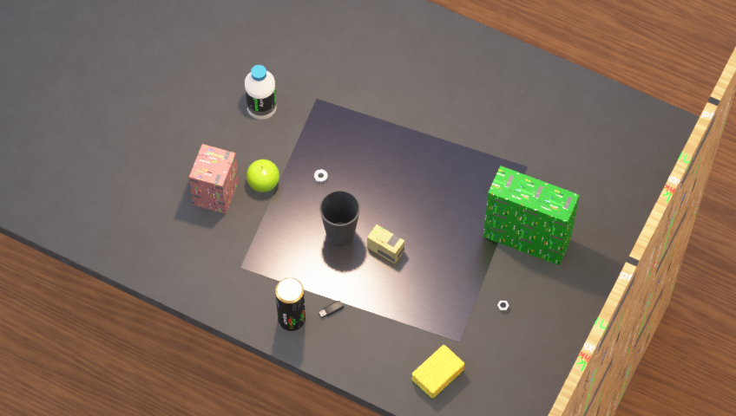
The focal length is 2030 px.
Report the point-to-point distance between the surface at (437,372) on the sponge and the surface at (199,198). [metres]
0.59 metres
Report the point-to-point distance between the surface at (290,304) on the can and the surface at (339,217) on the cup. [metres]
0.27 metres
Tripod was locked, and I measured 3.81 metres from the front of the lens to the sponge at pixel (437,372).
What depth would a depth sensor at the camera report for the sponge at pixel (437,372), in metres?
3.81 metres
